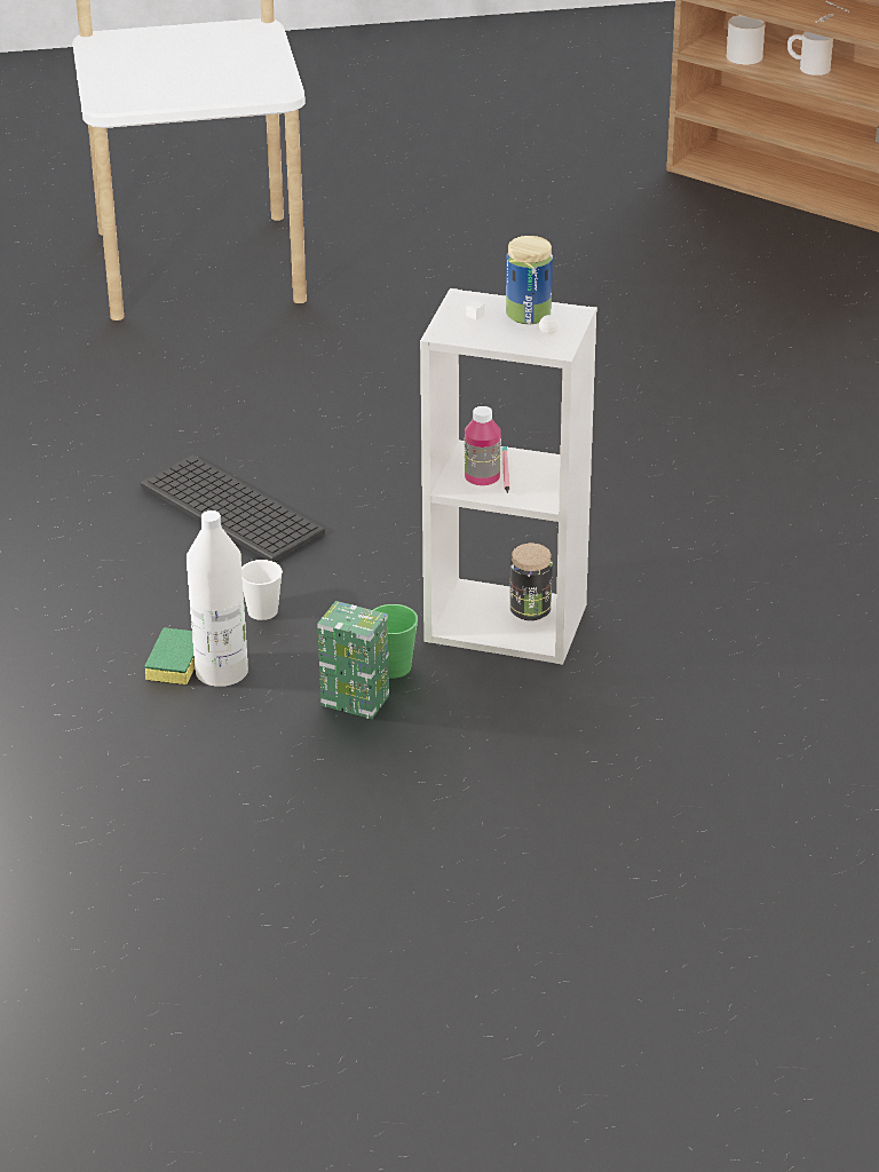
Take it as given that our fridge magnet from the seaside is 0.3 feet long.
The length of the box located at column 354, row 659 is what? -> 0.6 feet
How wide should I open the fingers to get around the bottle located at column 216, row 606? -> 0.3 feet
